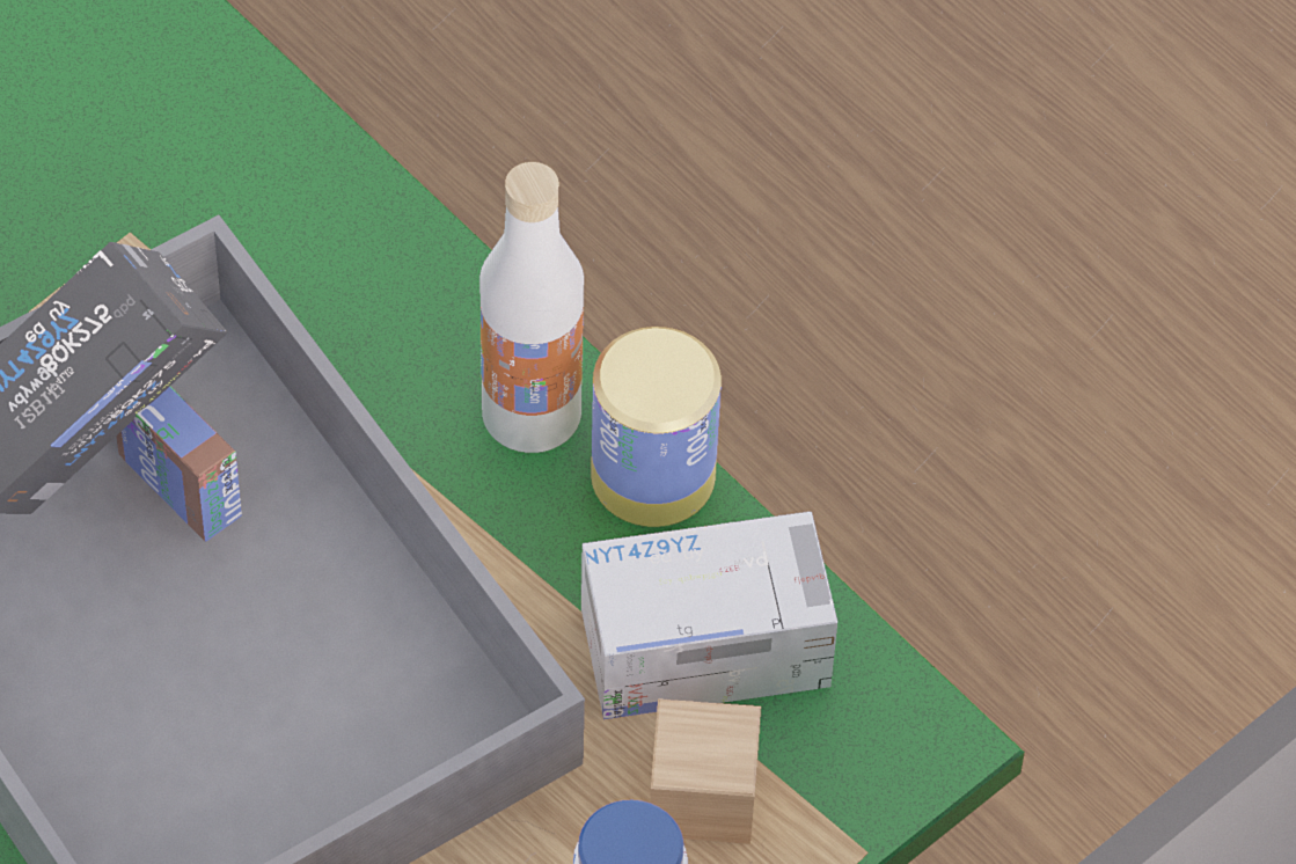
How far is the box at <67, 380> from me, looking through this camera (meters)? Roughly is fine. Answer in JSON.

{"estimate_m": 2.6}

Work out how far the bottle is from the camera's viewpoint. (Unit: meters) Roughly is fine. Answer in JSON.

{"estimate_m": 2.7}

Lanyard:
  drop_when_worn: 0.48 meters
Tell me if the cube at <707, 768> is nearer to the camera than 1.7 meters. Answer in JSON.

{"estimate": false}

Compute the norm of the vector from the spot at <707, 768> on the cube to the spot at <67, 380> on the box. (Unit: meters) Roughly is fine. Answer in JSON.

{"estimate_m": 0.4}

